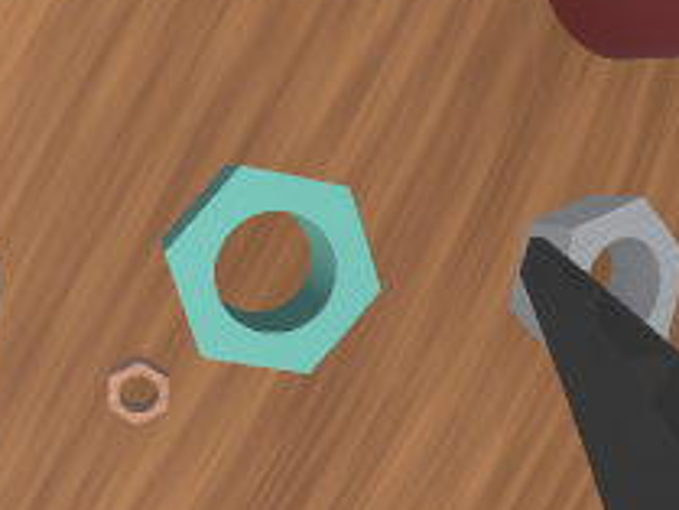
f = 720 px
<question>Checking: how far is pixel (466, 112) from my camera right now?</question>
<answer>~17 centimeters</answer>
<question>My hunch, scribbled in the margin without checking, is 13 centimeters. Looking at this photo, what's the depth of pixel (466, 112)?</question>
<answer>~17 centimeters</answer>
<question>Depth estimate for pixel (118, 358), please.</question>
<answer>~15.4 centimeters</answer>
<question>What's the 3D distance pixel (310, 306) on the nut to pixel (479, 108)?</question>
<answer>~6.4 centimeters</answer>
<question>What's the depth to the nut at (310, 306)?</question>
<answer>~15.1 centimeters</answer>
